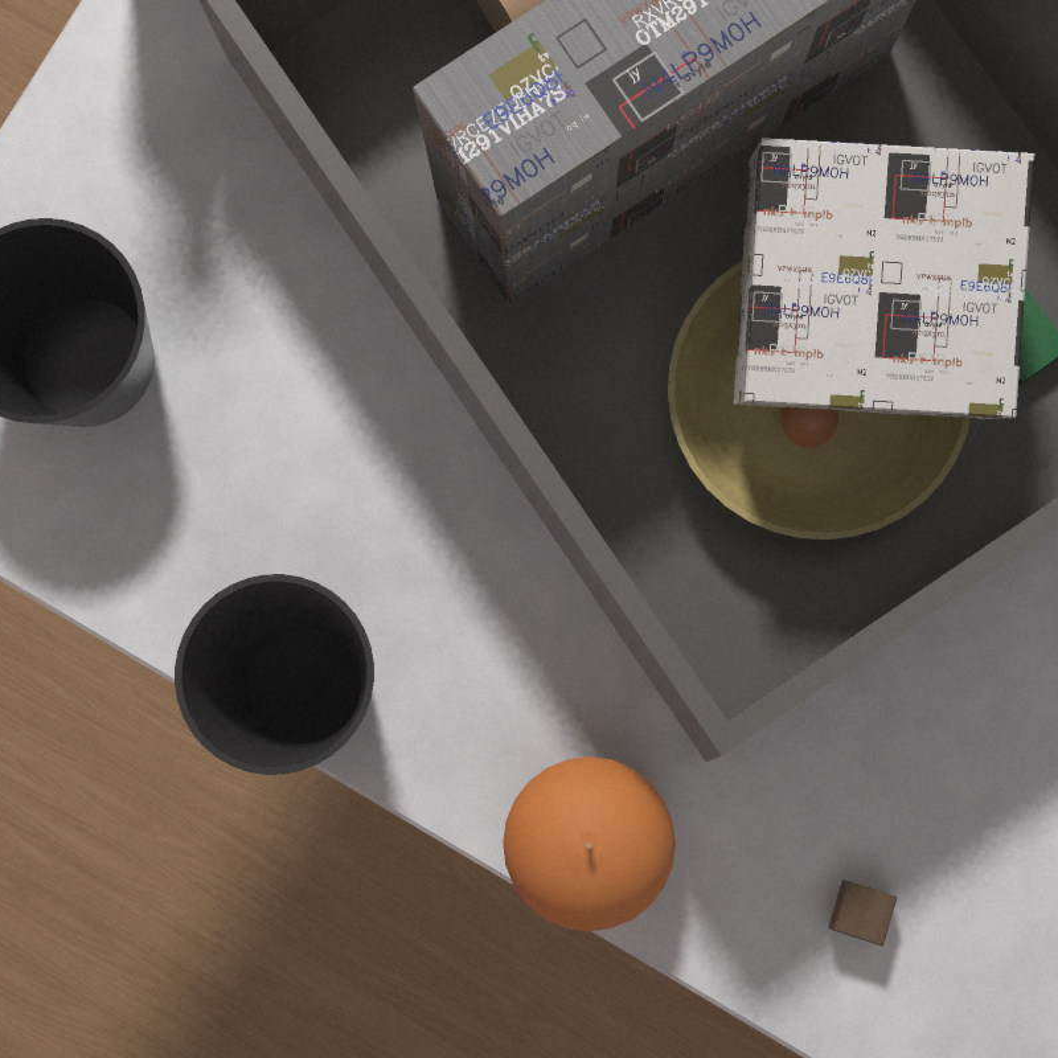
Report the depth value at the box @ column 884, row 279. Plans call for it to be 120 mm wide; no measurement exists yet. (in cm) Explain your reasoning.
Real span ≈ 11.3 cm
Opposite edges: (742, 270), (1024, 287)
Span in the image = √((1024 − 742)² + (287 − 270)²) = 283 px
Focal length ≈ 2060 px
Depth = focal length × real span ÷ span in the image = 2060 × 11.3 ÷ 283 = 82.3 cm
